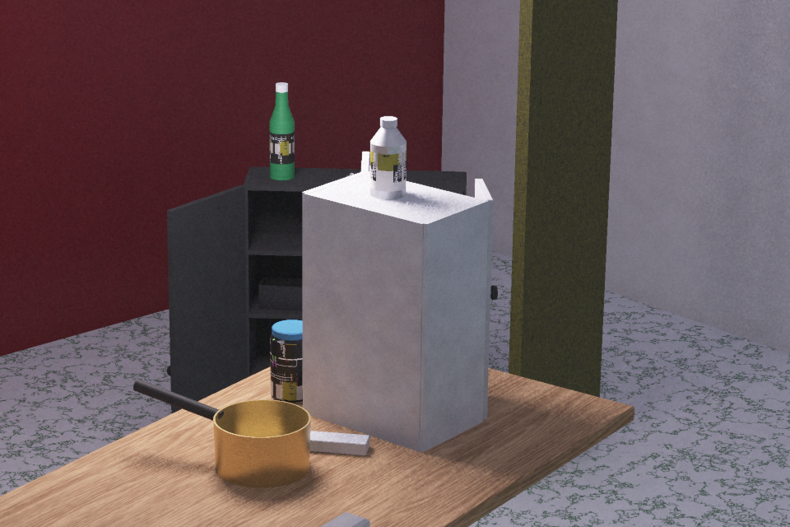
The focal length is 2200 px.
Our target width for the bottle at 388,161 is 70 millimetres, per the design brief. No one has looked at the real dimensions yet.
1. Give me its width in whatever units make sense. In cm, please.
6 centimeters
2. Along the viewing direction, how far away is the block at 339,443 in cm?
392 centimeters
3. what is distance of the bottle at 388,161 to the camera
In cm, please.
391 centimeters
